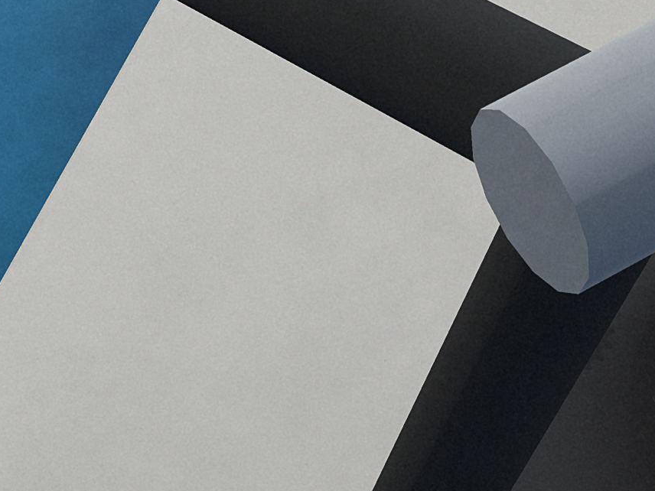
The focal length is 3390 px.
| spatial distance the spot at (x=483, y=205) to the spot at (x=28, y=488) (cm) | 31 |
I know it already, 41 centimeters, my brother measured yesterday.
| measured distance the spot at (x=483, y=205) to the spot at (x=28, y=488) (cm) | 41 |
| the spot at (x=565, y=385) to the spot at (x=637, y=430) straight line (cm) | 71 |
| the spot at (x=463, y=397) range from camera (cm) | 177 |
